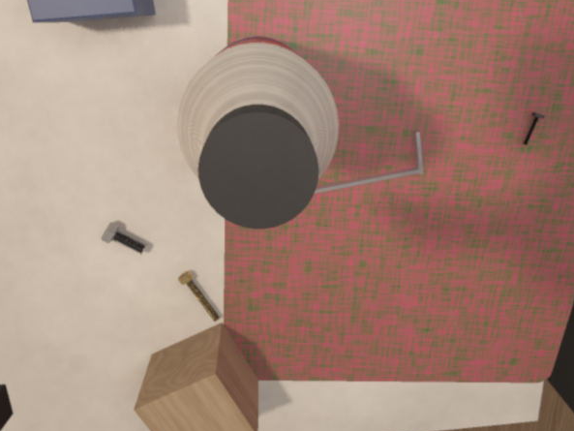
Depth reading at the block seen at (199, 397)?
Approx. 30 centimeters.
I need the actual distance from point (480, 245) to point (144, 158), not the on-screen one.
Approx. 22.2 centimeters.
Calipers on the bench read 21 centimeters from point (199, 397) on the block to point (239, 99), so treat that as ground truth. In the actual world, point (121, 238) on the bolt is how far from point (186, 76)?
Approx. 10.3 centimeters.
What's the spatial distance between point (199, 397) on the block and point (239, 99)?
21 centimeters.
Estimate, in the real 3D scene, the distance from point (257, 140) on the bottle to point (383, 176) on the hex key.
Approx. 19.6 centimeters.
